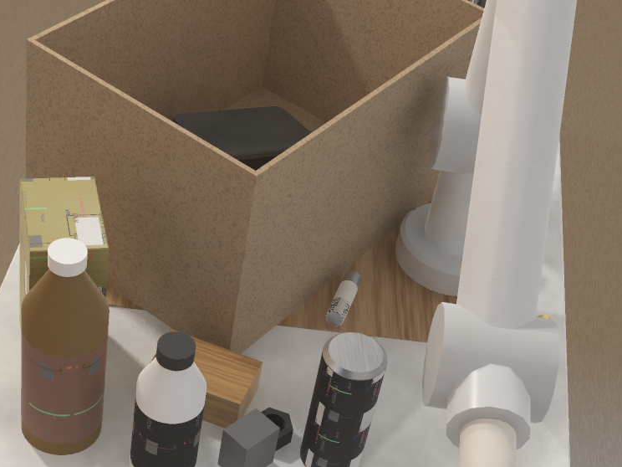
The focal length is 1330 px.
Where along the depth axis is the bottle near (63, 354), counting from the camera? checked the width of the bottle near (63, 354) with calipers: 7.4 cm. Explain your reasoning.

Actual span = 7.4 cm (as stated)
Opposite edges: (21, 345), (106, 348)
Span in pixels = √((106 − 21)² + (348 − 345)²) = 85 px
Distance from the camera = focal length × actual span / span in pixels = 1330 × 7.4 / 85 = 115.8 cm
